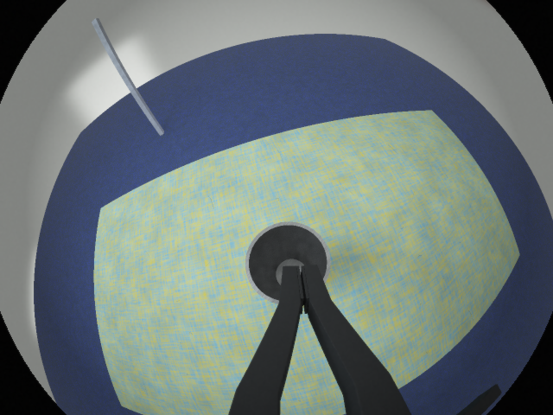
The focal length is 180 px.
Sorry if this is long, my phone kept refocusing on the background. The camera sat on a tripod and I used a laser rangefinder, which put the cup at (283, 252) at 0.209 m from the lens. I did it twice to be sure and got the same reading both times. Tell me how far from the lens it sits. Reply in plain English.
0.209 m, going by the figure you gave.

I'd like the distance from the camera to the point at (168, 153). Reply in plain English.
1.332 m from the camera.

